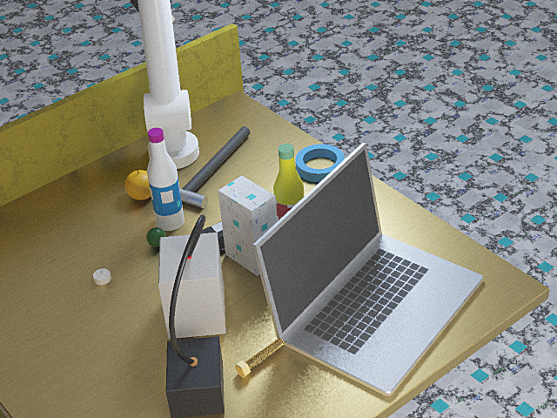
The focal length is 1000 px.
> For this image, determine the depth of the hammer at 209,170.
2.22 metres
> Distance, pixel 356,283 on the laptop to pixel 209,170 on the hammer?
0.48 metres
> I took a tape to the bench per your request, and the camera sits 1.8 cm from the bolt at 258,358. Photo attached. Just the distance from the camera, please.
It looks closer to 1.79 metres, so I'd double-check that 1.8 cm.
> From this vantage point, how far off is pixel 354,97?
3.8 metres
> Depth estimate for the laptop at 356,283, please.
1.93 metres
